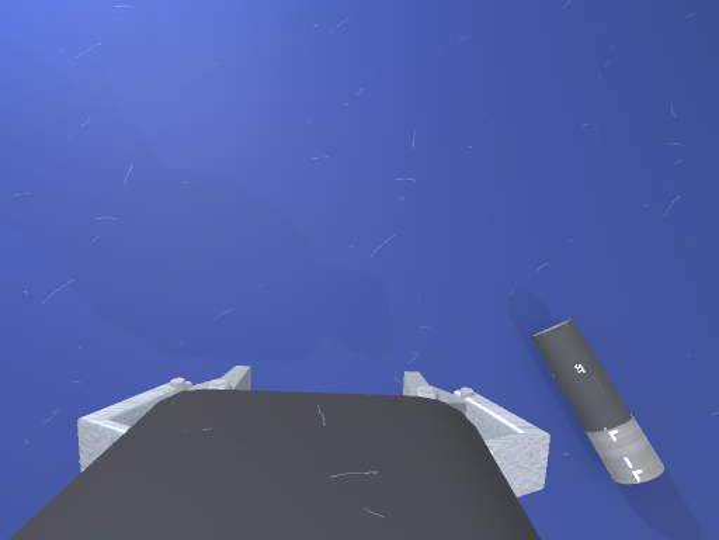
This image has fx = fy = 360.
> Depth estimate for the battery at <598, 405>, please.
Approximately 6.3 inches
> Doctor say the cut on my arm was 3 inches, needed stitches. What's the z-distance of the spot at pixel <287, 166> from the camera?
Approximately 8.8 inches
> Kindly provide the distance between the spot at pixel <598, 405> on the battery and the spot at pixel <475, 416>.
Approximately 2.9 inches
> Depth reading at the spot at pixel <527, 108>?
Approximately 9.5 inches
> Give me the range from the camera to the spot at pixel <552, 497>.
Approximately 6.5 inches
